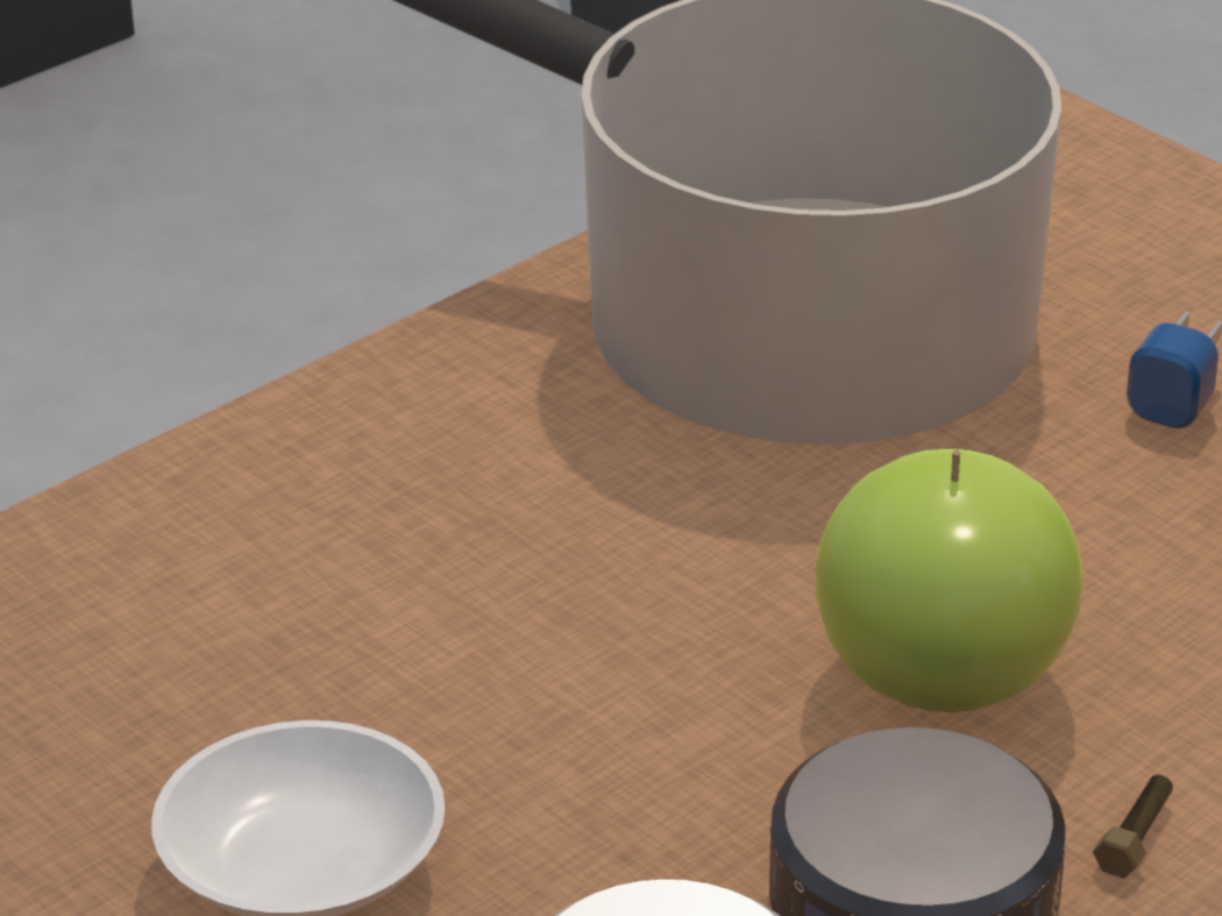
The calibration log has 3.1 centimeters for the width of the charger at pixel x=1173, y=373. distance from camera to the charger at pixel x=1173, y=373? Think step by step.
Real size = 3.1 cm (your figure)
Endpoints: (1129, 364), (1215, 374)
Size in the image = √((1215 - 1129)² + (374 - 364)²) = 87 px
Focal length ≈ 3350 px
Distance from the camera = focal length · real size / size in the image = 3350 · 3.1 / 87 = 119.4 cm
